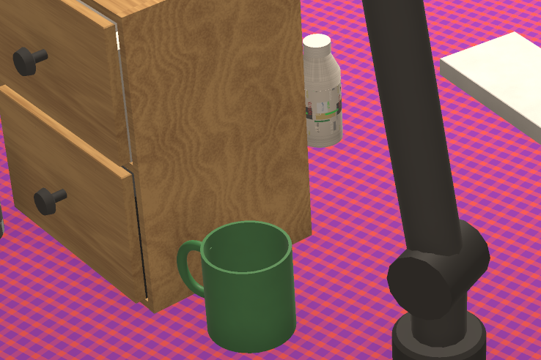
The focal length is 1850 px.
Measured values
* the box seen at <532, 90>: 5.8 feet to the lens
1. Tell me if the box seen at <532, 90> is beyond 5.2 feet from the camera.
Yes
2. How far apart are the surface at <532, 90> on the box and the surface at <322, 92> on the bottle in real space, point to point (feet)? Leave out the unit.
0.7
